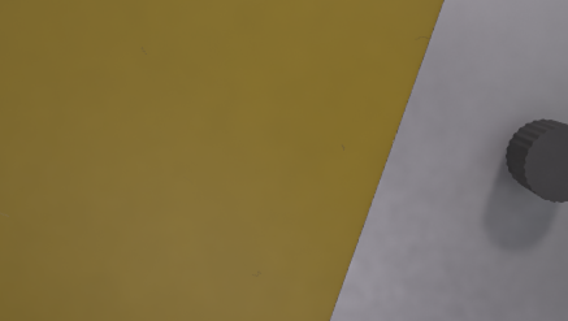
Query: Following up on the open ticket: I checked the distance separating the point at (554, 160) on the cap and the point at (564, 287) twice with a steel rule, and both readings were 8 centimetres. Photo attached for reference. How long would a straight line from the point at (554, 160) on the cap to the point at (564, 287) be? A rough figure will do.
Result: 8 centimetres
